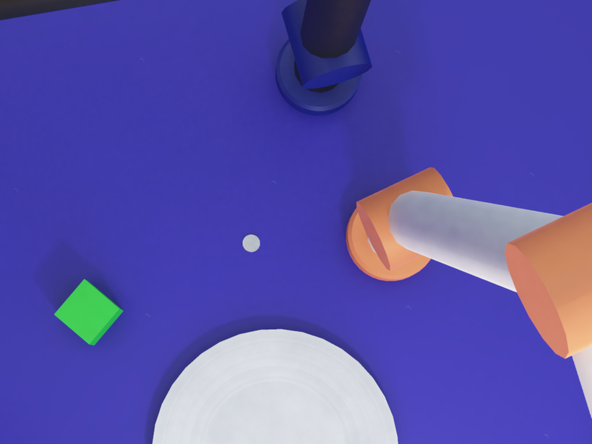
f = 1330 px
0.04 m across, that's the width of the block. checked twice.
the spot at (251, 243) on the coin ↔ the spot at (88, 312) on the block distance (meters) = 0.15
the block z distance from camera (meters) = 1.06
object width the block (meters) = 0.04
